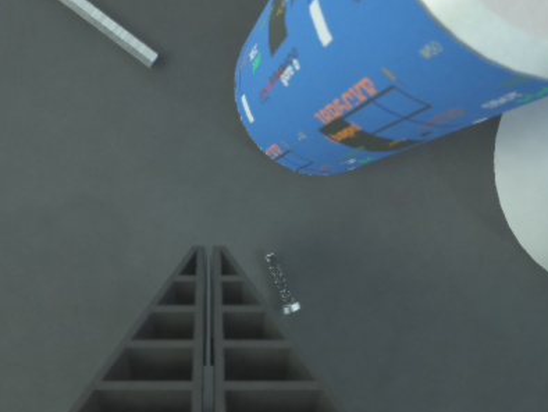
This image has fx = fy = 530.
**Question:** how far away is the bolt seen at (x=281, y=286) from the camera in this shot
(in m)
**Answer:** 0.199

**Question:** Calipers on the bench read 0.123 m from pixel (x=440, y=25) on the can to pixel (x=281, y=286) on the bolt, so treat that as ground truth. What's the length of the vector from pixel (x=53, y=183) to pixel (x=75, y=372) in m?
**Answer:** 0.069

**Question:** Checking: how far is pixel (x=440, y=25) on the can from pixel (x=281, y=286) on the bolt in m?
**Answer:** 0.123

